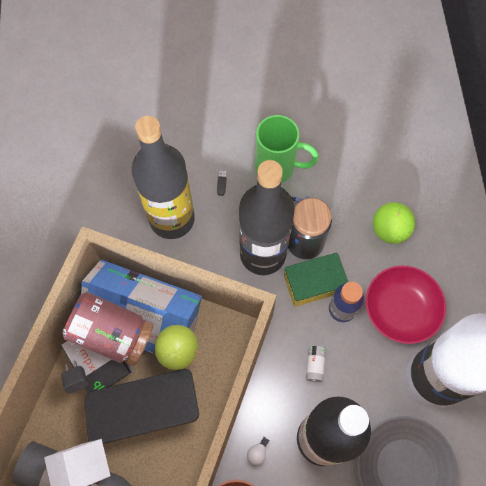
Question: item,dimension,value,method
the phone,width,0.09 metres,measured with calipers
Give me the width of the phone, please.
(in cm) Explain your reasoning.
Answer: Actual size = 9.0 cm (as stated)
No estimate is needed, so the answer is 9.0 cm.
